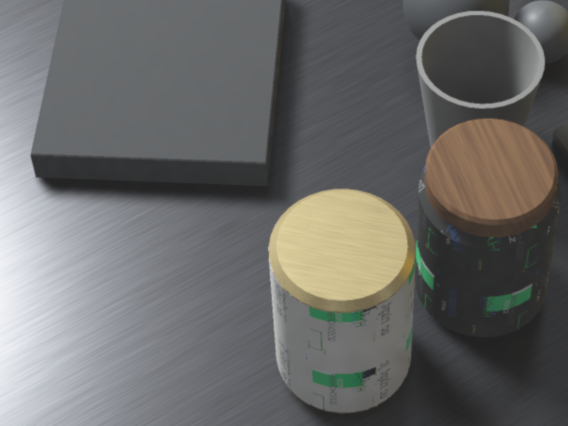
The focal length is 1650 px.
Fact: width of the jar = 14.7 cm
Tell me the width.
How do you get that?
Physical size = 14.7 cm (from the question)
Answer: 14.7 cm
